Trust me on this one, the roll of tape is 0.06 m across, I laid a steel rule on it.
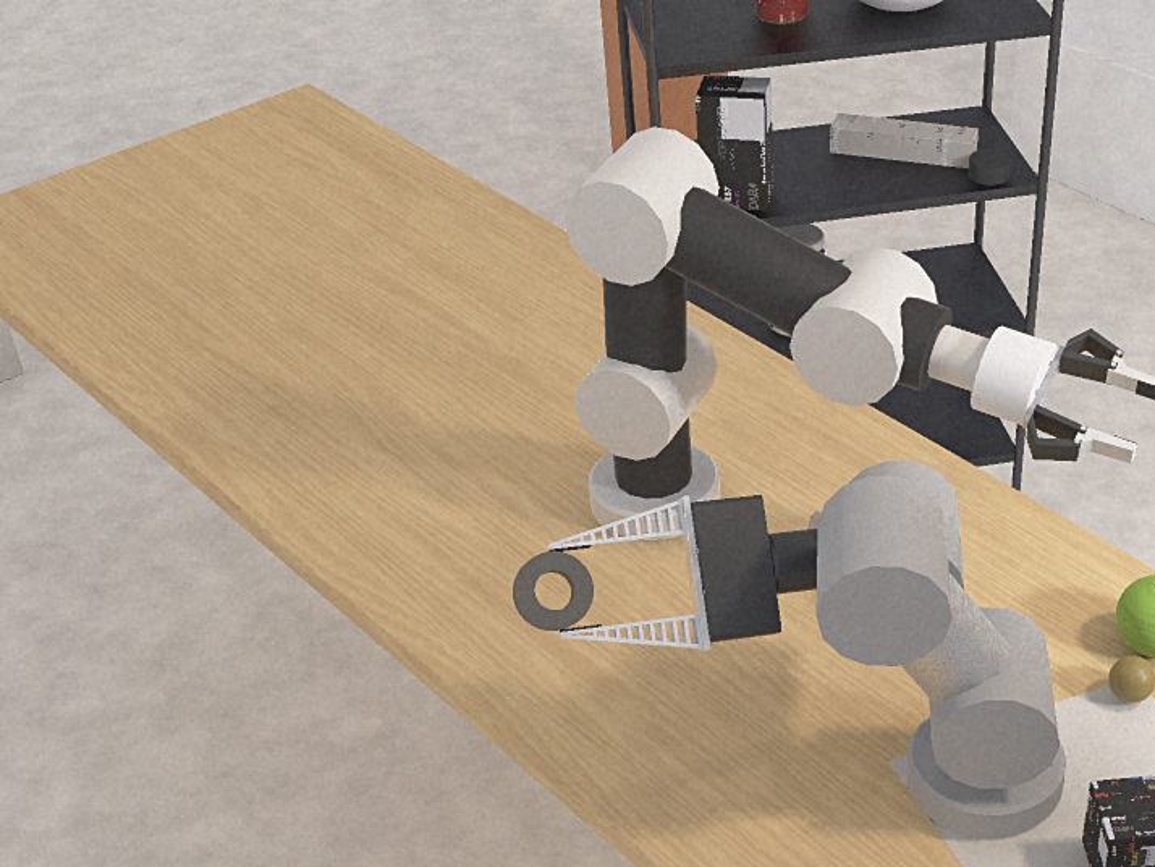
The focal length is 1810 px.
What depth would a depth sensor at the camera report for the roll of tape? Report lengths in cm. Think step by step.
Real size ≈ 6.0 cm (as stated)
Edges: (513, 591), (592, 591)
Size in pixels = 592 - 513 = 79 px
Depth = focal length * real size / size in pixels = 1810 * 6.0 / 79 = 137.5 cm
